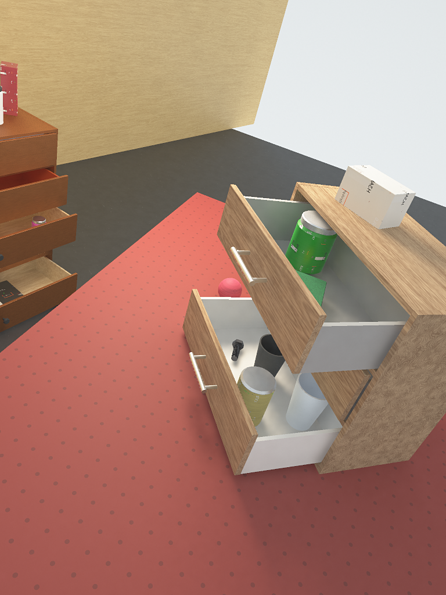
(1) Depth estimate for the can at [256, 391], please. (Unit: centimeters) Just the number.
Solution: 91
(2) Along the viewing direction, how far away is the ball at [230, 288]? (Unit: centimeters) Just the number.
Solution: 129
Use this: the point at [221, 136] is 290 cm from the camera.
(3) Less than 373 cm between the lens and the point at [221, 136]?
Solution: Yes
